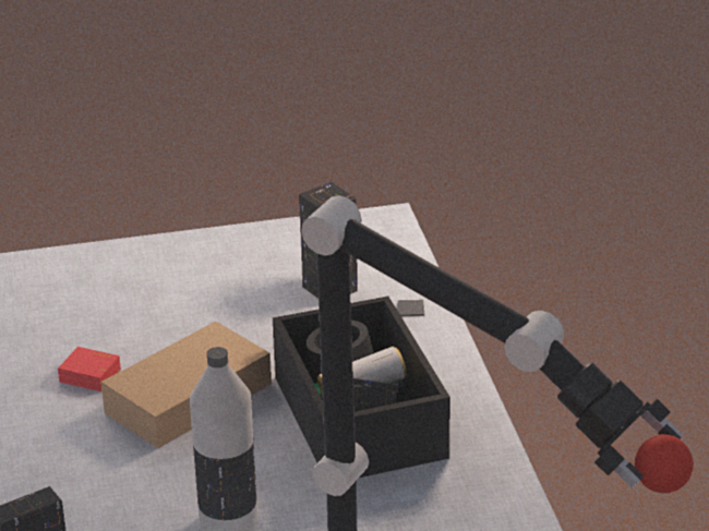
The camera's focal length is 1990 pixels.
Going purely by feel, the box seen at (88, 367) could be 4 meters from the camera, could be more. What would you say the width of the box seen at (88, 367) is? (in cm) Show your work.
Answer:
Depth ≈ 328.3 cm
Edge pixels: (63, 363), (113, 374)
Size in pixels = √((113 − 63)² + (374 − 363)²) = 51 px
Actual size = depth × size in pixels / focal length = 328.3 × 51 / 1990 = 8.4 cm
